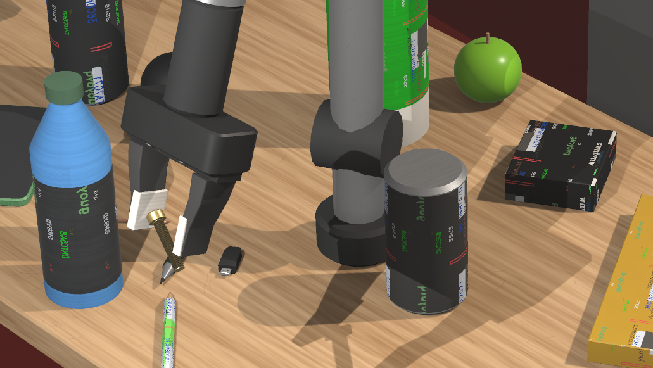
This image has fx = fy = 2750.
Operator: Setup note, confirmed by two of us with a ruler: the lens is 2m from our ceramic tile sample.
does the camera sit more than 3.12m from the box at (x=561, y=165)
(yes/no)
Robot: No.
